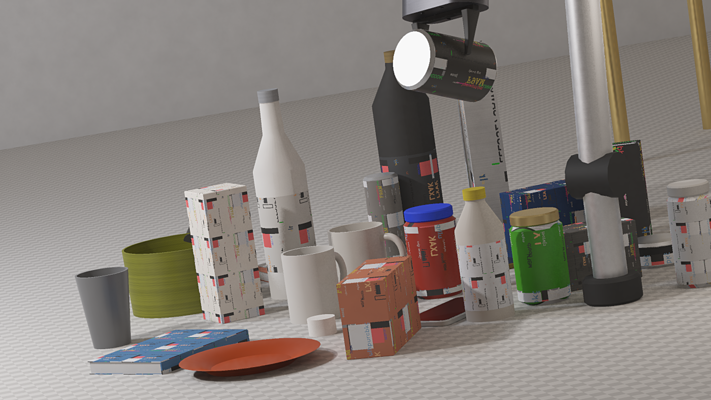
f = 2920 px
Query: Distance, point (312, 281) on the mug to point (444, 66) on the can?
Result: 1.9 ft
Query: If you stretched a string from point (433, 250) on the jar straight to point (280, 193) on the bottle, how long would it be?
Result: 0.9 ft
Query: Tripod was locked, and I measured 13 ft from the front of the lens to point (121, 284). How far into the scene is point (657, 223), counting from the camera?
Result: 14.4 ft
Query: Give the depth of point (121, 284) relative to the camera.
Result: 13 ft
